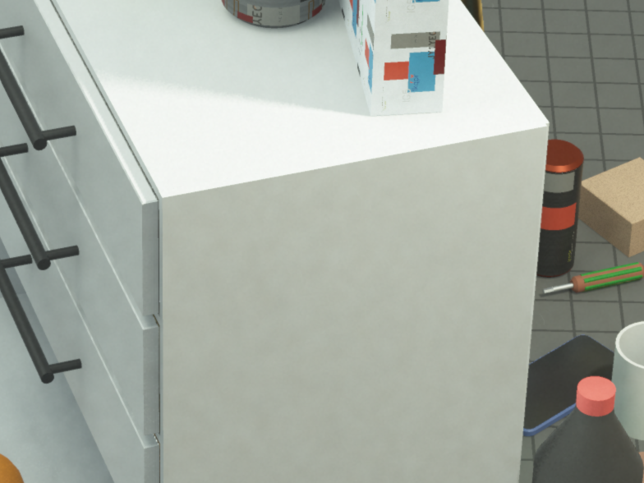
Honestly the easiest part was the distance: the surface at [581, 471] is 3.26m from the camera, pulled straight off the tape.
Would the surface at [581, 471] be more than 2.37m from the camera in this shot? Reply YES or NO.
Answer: YES
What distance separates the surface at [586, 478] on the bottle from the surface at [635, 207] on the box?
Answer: 0.9m
